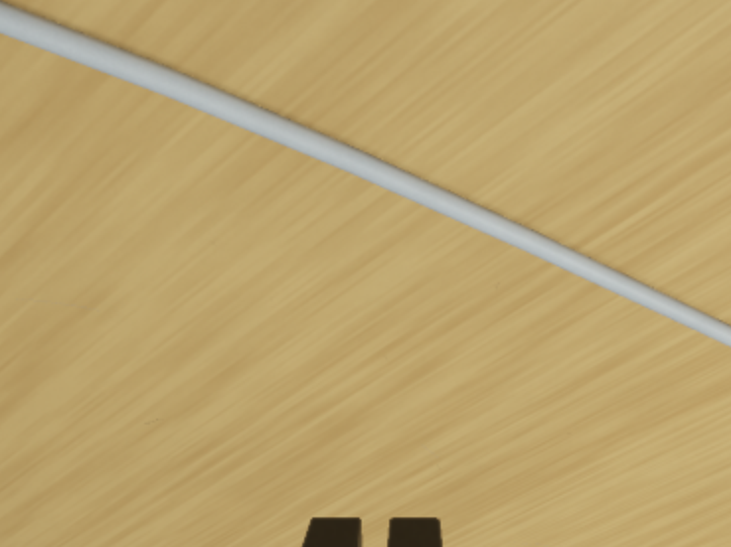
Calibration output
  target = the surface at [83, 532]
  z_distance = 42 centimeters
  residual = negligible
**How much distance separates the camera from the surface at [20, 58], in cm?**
23.3

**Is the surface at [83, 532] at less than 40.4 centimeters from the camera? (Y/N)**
N

